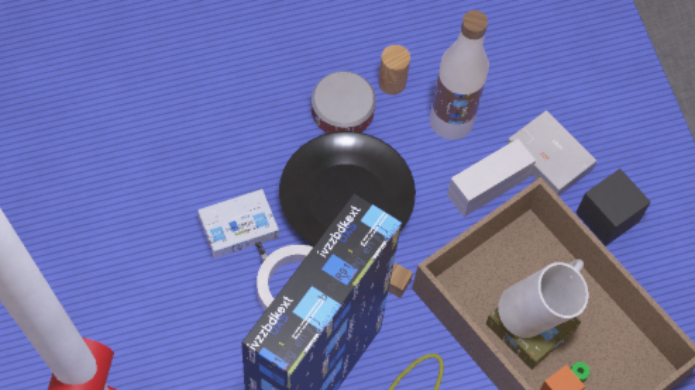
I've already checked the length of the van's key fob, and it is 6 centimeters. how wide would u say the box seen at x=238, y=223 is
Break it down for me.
Distance from the camera: about 172.7 cm
Opposite edges: (206, 234), (271, 212)
Size in pixels = sqrt((271 - 206)^2 + (234 - 212)^2) = 69 px
Focal length: about 1360 px
Real size = distance from the camera * size in pixels / focal length = 172.7 * 69 / 1360 = 8.8 cm
